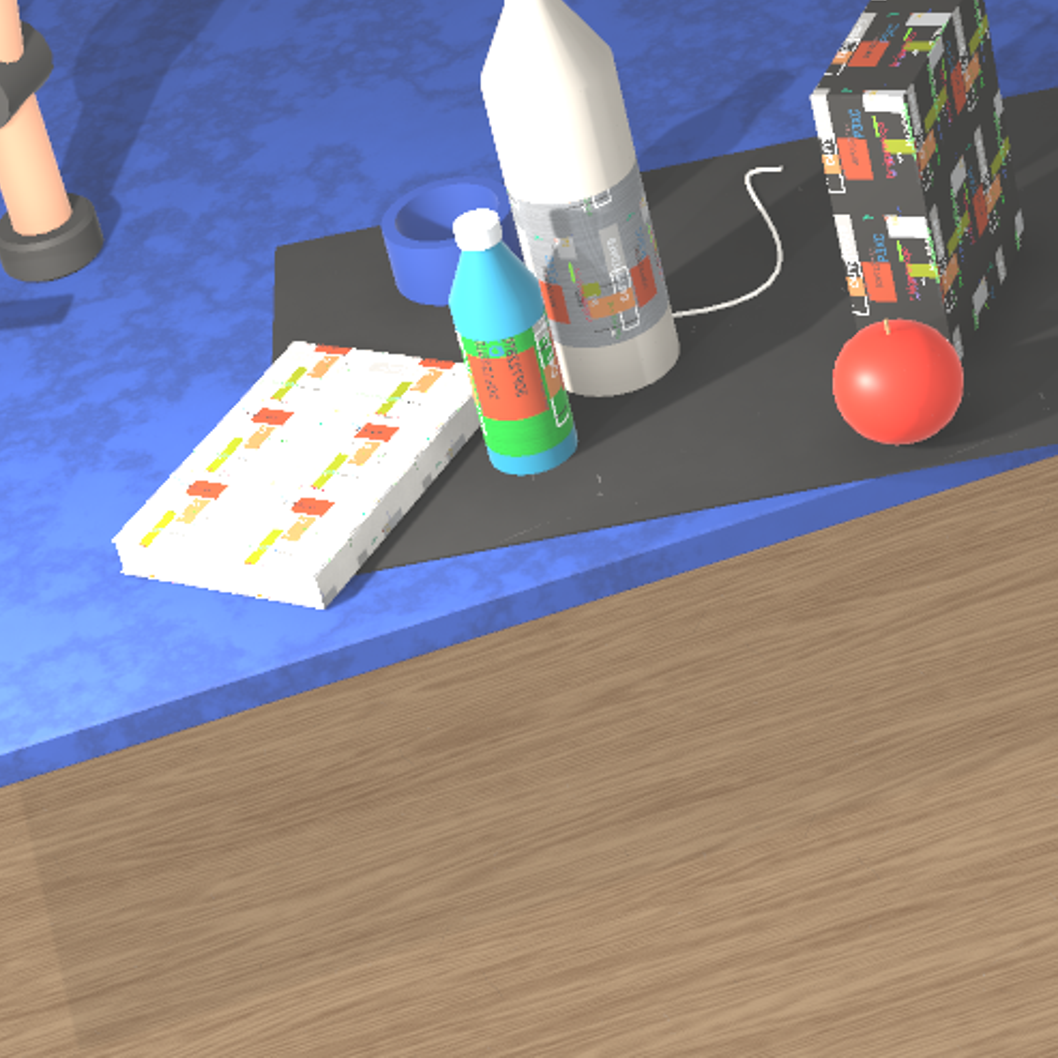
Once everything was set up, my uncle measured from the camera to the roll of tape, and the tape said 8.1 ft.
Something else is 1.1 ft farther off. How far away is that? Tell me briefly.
That would be 9.2 ft.
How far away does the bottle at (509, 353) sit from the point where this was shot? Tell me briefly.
That's 7.2 ft.
